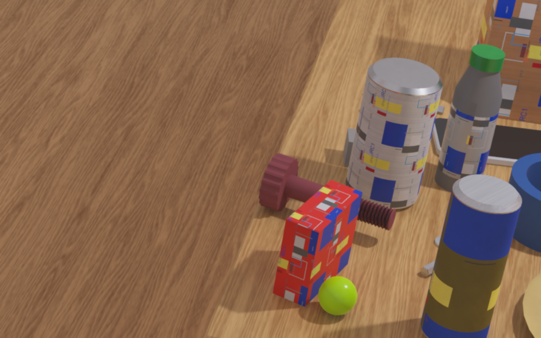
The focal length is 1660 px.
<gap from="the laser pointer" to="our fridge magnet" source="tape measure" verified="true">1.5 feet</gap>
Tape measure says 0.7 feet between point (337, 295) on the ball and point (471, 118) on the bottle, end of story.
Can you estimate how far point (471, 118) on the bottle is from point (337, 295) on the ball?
0.7 feet

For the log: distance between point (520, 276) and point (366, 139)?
0.5 feet

